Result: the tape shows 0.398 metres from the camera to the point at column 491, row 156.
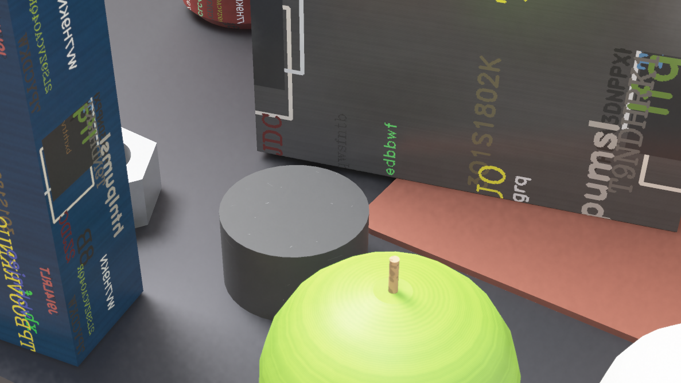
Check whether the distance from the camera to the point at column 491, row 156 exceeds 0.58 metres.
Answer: No.
